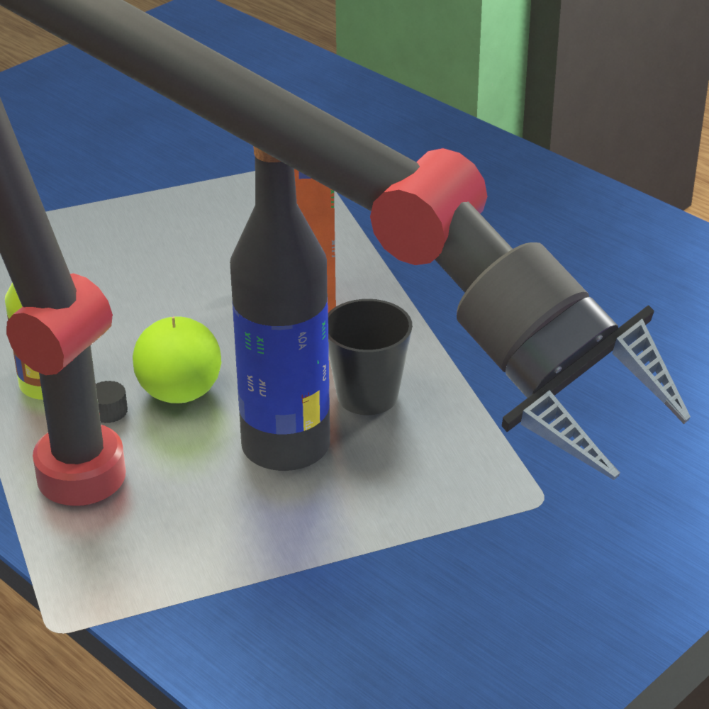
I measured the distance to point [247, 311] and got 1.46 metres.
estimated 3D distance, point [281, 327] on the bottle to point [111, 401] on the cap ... 0.24 metres.
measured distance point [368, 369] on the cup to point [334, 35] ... 2.54 metres.
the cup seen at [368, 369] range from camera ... 1.58 metres.
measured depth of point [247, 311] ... 1.46 metres.
